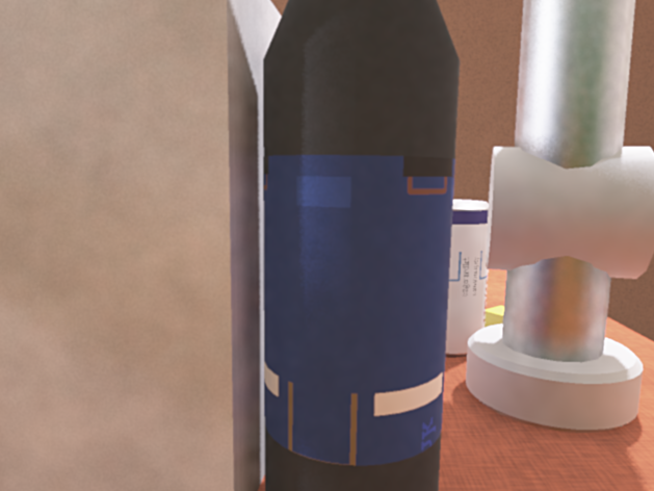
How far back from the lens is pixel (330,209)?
Estimated at 6.7 in.
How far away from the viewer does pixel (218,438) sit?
It's roughly 7.5 in from the lens.
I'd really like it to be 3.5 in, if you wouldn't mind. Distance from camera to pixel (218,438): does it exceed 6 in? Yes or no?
Yes
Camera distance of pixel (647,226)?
The depth is 10.6 in.
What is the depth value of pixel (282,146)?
Close to 7 in.
